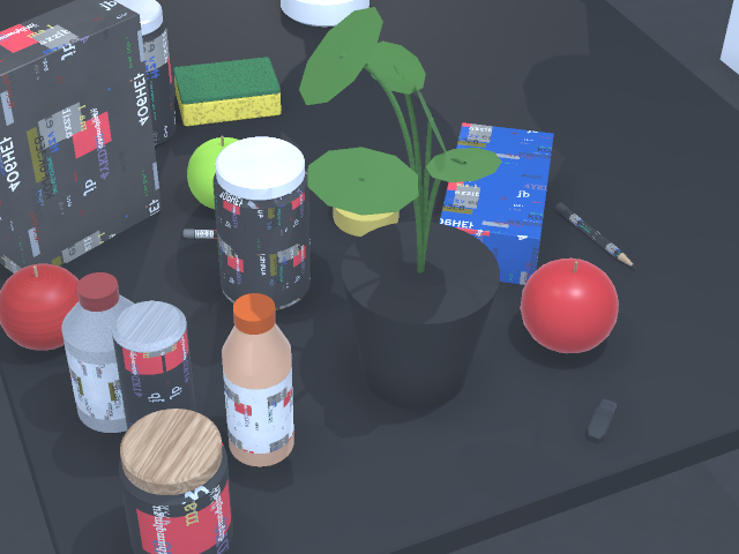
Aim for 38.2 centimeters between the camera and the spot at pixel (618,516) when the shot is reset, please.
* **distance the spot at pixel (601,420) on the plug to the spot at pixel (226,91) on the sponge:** 55.1 centimeters
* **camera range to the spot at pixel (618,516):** 182.8 centimeters
